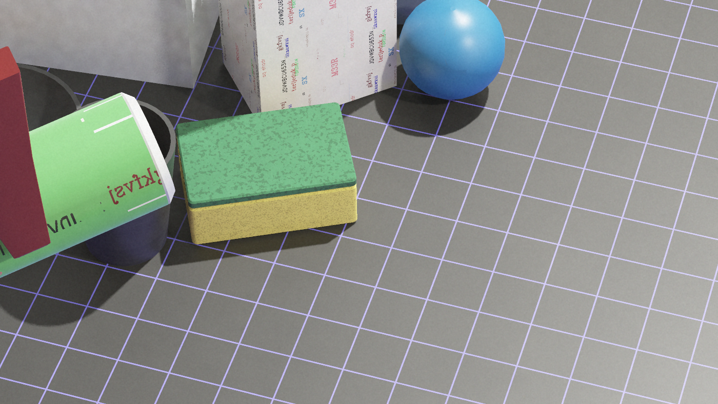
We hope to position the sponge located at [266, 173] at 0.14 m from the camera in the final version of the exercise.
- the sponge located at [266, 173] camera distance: 1.49 m
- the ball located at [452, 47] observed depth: 1.54 m
